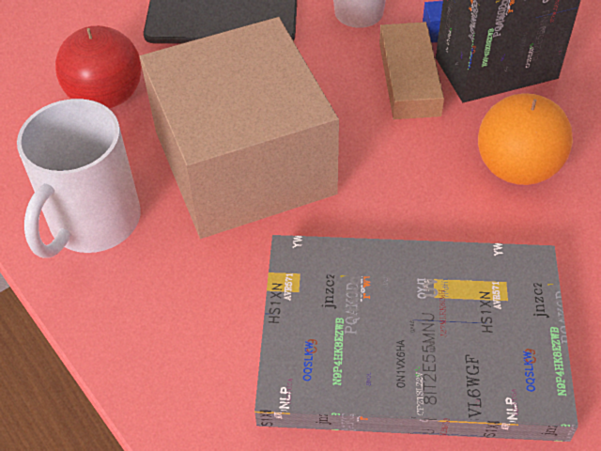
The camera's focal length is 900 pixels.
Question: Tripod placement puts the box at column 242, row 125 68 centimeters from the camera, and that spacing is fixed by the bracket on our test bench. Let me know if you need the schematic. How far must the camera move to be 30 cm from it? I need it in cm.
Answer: 38 cm.

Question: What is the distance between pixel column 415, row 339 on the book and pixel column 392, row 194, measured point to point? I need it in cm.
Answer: Approximately 15.6 cm.

